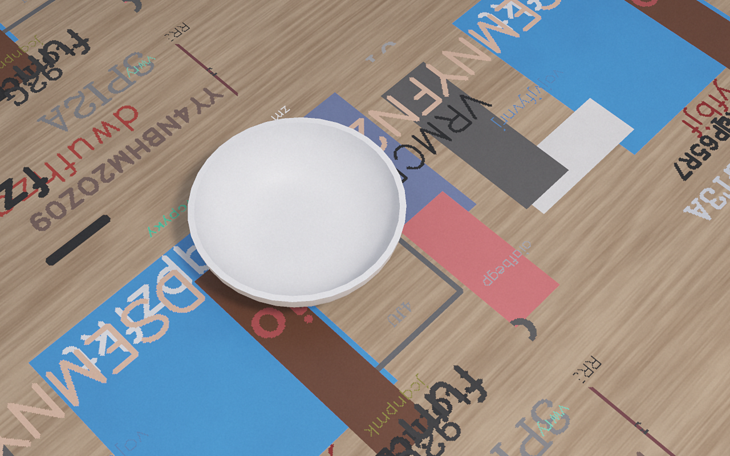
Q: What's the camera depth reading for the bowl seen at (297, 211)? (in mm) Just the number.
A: 548
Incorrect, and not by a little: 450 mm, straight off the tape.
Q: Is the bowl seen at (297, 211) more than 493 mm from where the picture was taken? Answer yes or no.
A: No
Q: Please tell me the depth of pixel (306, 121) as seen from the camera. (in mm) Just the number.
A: 446
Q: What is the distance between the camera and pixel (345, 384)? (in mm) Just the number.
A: 414
